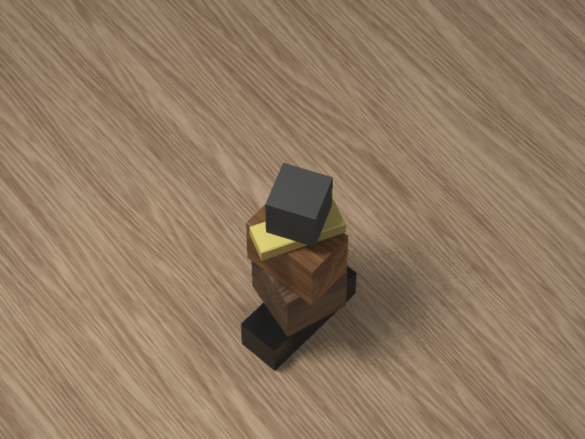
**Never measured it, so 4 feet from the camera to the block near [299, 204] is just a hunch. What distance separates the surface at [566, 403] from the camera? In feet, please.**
The depth is 4.7 feet.

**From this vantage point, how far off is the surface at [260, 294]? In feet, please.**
It's about 4.7 feet away.

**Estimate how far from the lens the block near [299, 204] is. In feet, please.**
It's about 4.3 feet away.

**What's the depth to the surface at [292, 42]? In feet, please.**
I'd estimate 5.3 feet.

